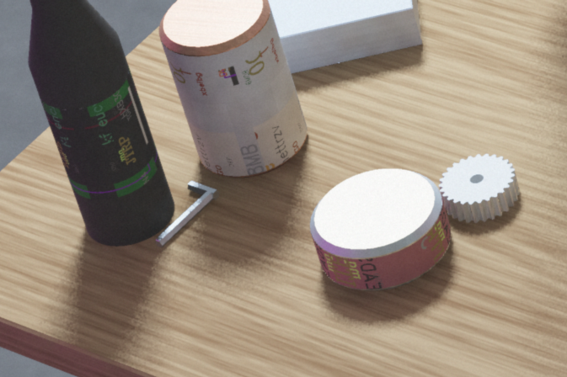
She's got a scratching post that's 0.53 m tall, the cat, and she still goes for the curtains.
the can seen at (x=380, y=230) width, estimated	0.08 m
